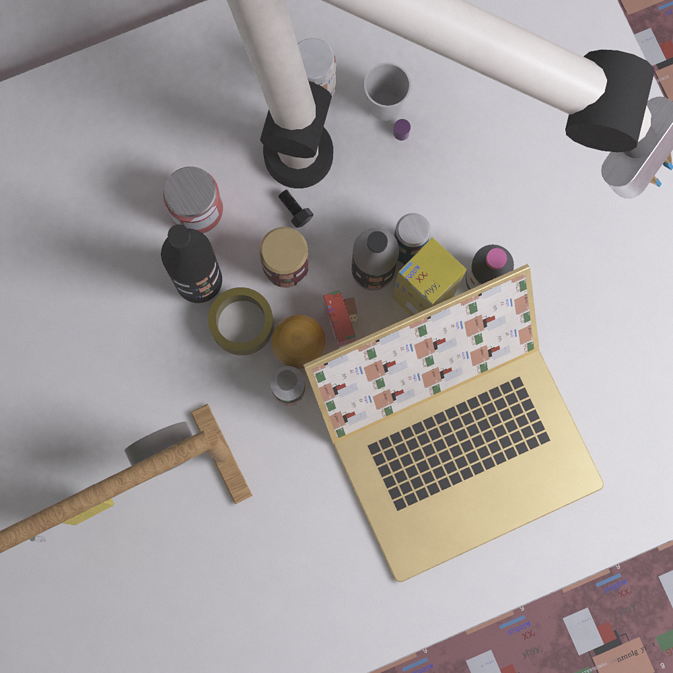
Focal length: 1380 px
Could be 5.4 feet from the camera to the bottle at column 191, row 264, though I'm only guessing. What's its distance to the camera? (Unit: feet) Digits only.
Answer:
6.5
